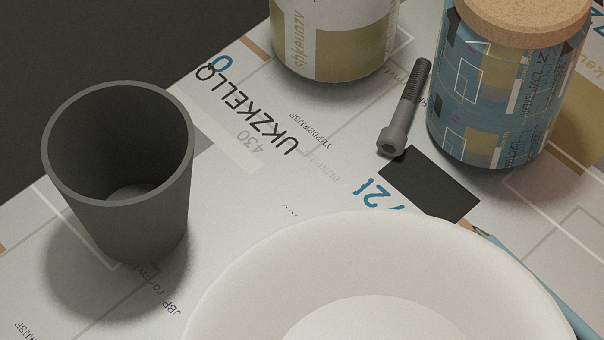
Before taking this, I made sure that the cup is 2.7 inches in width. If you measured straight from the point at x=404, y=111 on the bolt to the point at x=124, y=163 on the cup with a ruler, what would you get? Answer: 6.1 inches
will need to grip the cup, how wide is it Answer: 2.7 inches
